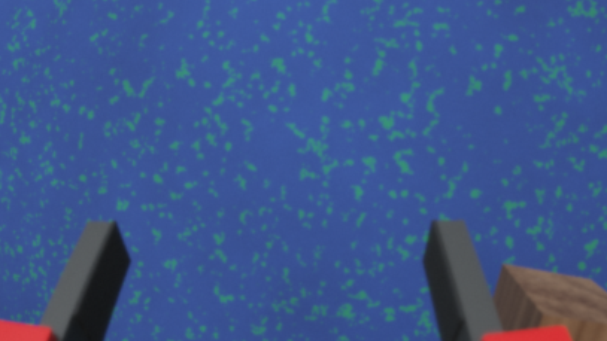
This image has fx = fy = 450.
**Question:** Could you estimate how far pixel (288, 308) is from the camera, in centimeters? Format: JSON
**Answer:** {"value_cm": 15}

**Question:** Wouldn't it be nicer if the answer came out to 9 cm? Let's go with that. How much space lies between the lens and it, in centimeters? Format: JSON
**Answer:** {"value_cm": 15}

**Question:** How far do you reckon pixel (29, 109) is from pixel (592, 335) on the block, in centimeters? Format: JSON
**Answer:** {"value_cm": 22}

